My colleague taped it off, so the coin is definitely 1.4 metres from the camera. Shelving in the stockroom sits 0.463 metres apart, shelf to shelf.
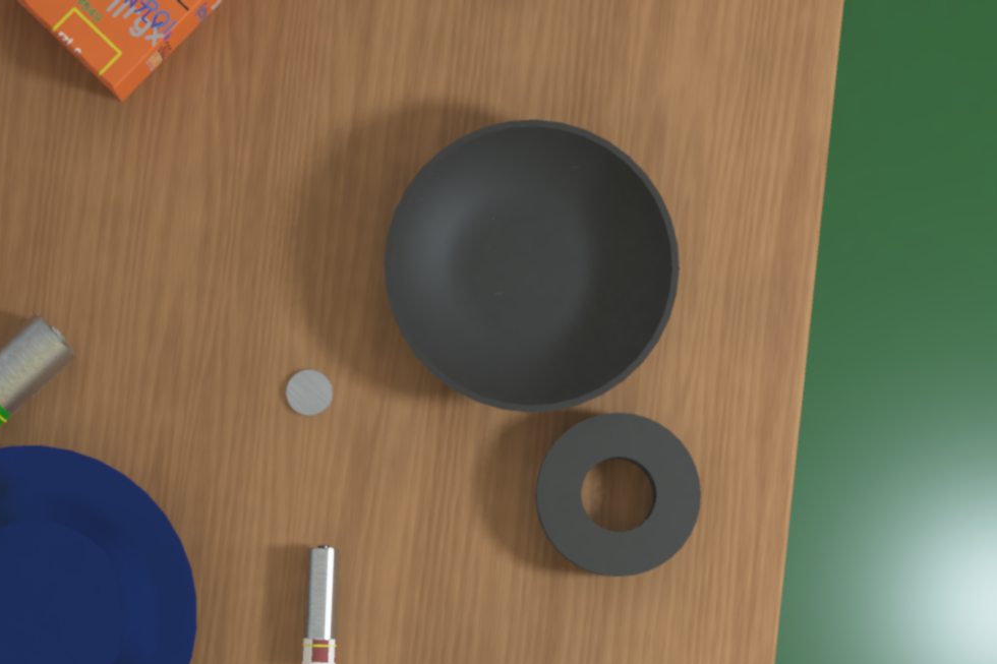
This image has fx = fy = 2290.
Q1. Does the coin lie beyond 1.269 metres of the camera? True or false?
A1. true

